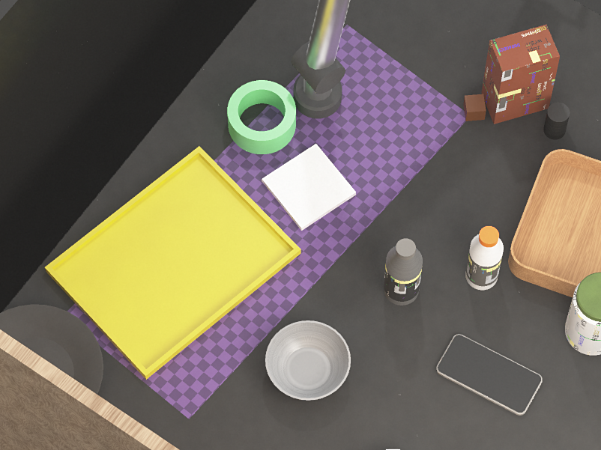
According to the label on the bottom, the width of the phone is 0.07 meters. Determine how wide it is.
0.07 meters

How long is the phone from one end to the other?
approx. 0.15 meters

